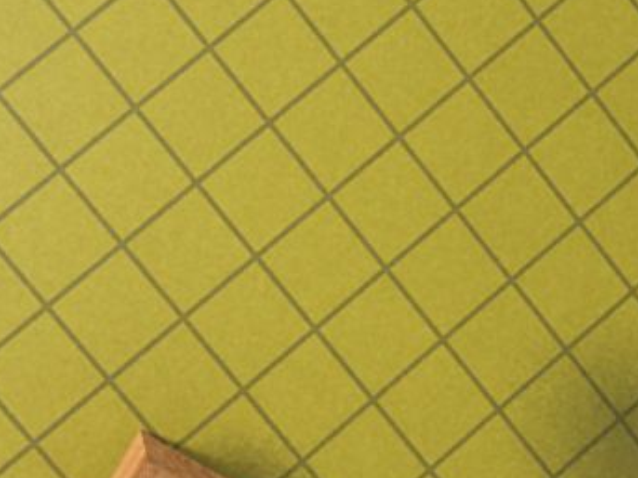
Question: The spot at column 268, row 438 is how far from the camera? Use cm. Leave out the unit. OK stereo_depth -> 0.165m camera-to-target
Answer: 16.5

